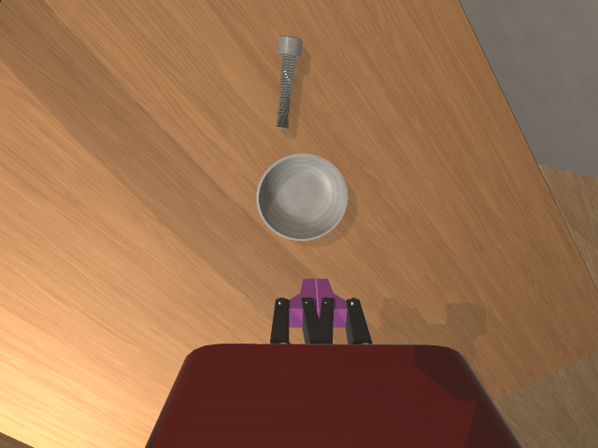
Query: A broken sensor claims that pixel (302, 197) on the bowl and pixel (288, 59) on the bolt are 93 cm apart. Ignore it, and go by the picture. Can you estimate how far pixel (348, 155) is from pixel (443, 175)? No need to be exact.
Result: 13 cm.
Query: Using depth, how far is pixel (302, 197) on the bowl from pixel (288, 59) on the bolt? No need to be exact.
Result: 16 cm.
